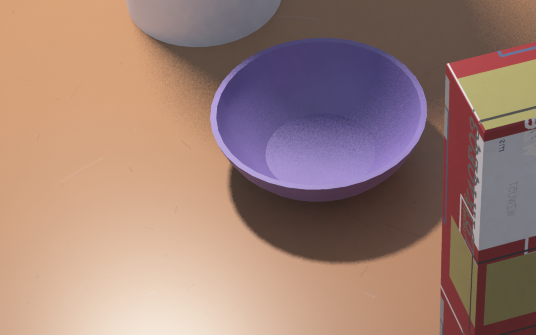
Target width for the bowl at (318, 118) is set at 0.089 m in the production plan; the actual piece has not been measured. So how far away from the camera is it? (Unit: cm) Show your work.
Real size ≈ 10.5 cm
Opposite edges: (210, 122), (426, 116)
Size in pixels = sqrt((426 - 210)^2 + (122 - 116)^2) = 216 px
Focal length ≈ 1650 px
Distance = focal length * real size / size in pixels = 1650 * 10.5 / 216 = 80.2 cm
